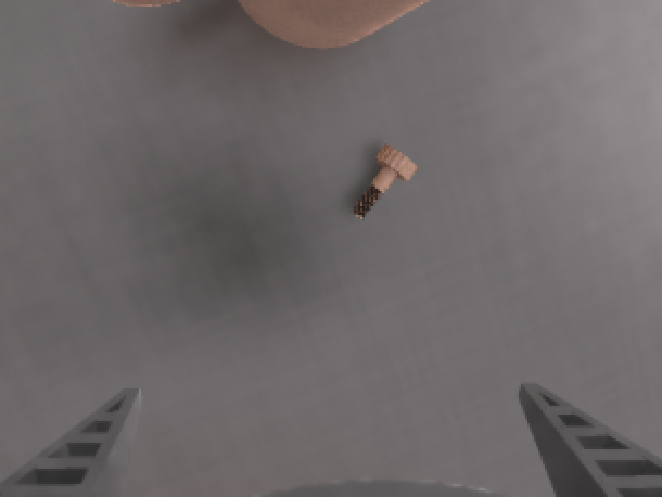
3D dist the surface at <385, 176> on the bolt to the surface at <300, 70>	0.05 meters.
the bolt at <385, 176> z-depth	0.2 meters.
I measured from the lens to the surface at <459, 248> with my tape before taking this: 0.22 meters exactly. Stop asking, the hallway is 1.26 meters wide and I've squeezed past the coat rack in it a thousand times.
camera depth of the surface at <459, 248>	0.22 meters.
